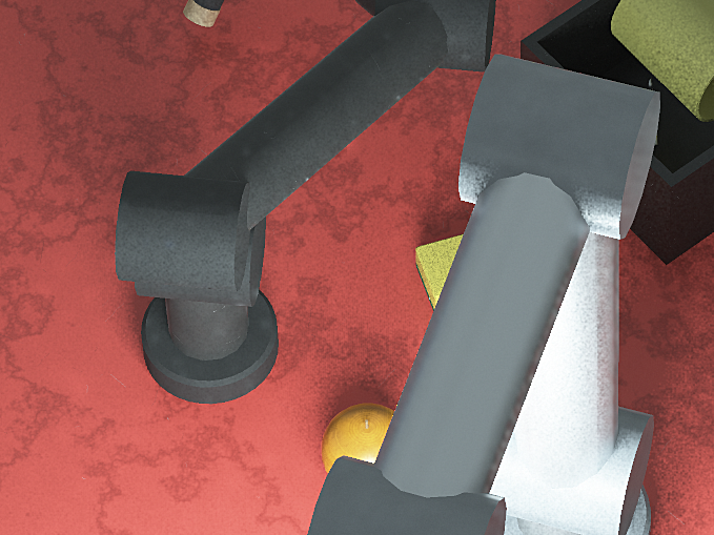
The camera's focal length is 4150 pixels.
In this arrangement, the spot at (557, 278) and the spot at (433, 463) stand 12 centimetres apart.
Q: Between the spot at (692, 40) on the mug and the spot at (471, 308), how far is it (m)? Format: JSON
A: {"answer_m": 0.56}
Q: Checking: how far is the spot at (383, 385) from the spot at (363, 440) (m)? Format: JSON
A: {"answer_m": 0.09}
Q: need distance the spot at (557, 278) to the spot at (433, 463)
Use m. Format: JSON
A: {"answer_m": 0.12}
